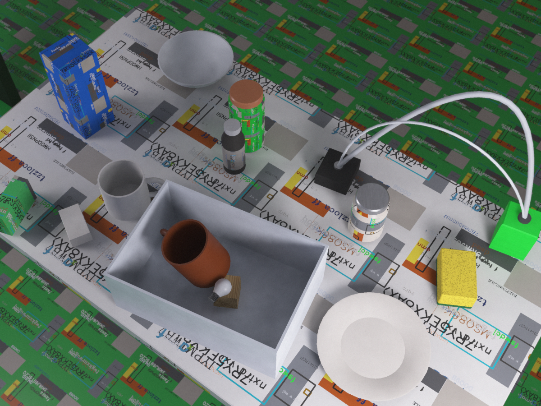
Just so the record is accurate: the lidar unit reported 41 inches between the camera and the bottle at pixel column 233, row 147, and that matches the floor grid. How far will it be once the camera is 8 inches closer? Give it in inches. 33 inches
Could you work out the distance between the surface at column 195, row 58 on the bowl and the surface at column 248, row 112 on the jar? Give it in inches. about 9.9 inches
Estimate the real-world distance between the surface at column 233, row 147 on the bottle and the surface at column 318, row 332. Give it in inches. about 11.9 inches
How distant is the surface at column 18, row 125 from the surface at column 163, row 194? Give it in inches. about 13.4 inches
